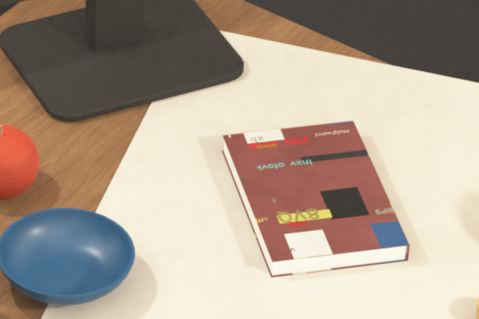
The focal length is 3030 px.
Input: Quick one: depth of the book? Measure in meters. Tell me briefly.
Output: Depth: 2.94 m.
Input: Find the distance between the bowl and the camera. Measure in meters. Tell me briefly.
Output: Around 2.89 m.
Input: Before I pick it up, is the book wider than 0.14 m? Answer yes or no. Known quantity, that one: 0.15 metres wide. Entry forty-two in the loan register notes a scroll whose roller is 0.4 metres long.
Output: yes
